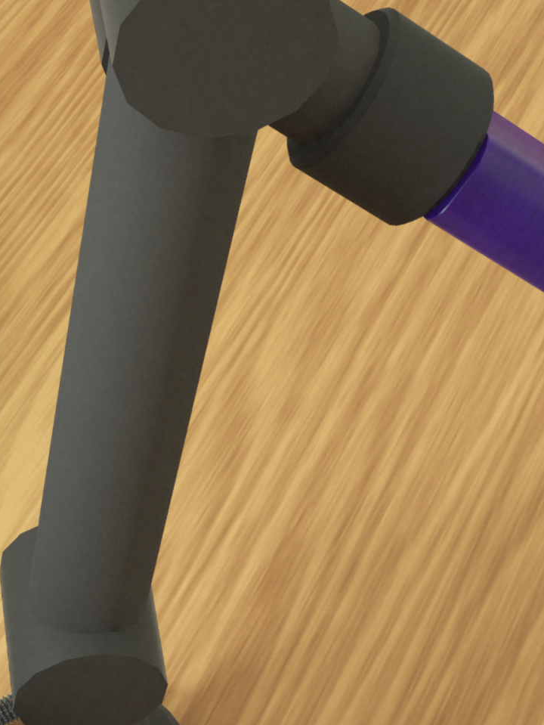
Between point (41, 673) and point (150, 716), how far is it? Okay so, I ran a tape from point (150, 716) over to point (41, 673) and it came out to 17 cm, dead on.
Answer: 17 cm.
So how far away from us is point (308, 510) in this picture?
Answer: 109.7 cm.
